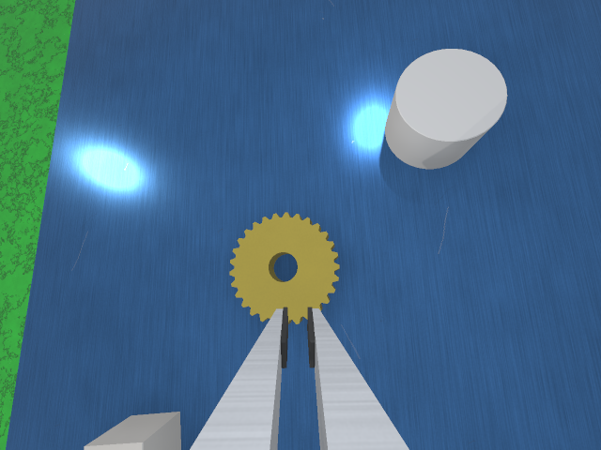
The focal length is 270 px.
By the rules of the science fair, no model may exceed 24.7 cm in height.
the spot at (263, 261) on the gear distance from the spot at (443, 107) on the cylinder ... 10.1 cm
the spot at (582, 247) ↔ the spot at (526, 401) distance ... 7 cm
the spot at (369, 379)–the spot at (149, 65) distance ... 21.8 cm
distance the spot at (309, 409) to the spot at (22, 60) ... 179.9 cm
